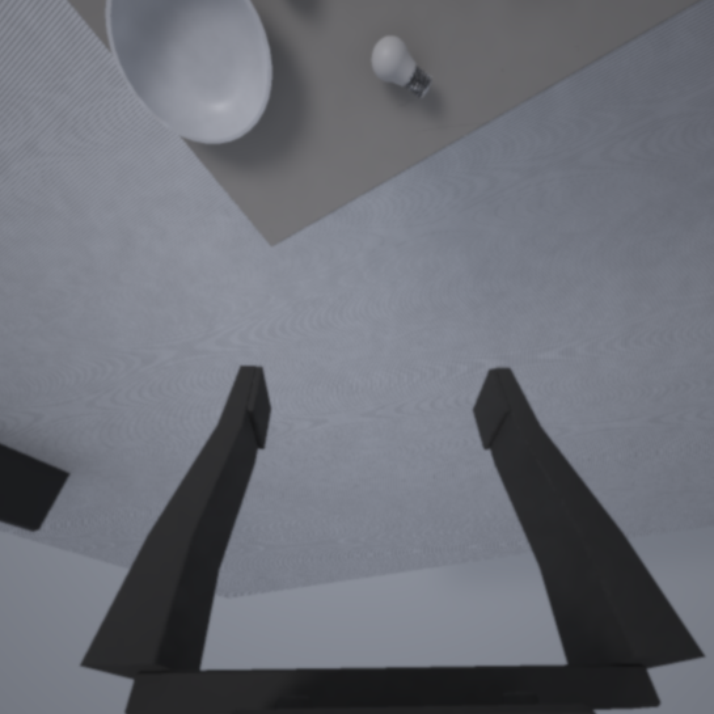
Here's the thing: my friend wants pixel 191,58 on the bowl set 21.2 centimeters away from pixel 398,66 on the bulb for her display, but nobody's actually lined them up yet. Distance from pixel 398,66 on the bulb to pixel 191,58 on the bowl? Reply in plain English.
Straight line: 16 centimeters.
